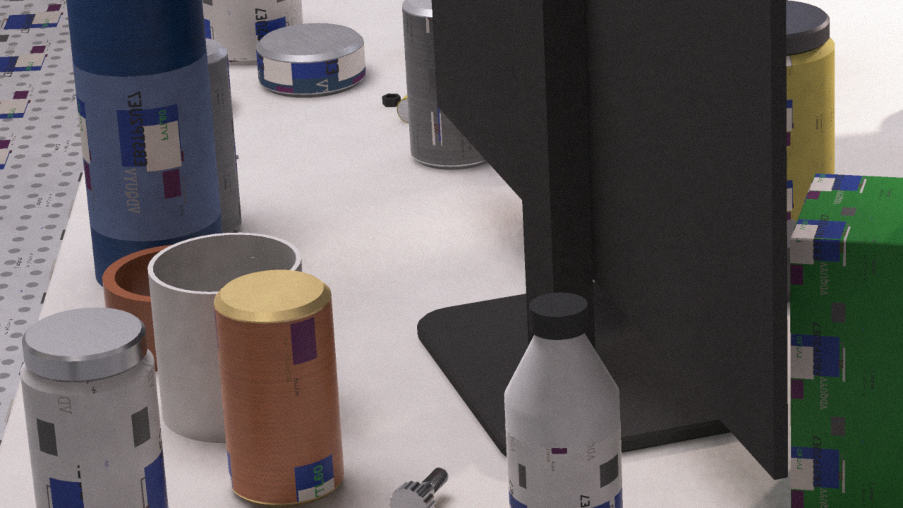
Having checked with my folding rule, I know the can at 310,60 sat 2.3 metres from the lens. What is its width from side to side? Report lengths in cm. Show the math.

Depth = 230.0 cm (your figure)
Edge pixels: (257, 63), (364, 56)
Apparent span = √((364 − 257)² + (63 − 56)²) = 107 px
Focal length ≈ 2920 px
Physical span = depth × apparent span ÷ focal length = 230.0 × 107 ÷ 2920 = 8.4 cm
